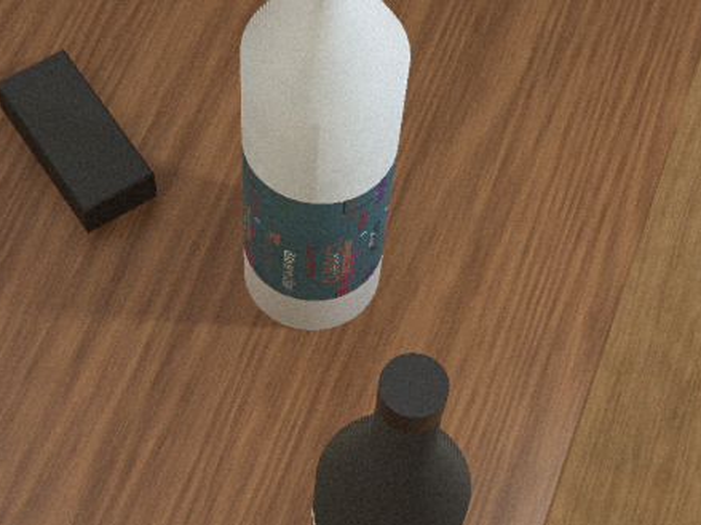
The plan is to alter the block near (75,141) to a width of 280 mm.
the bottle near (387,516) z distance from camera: 742 mm.
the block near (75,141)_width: 57 mm.
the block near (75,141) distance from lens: 1039 mm.
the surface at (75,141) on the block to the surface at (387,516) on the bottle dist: 413 mm.
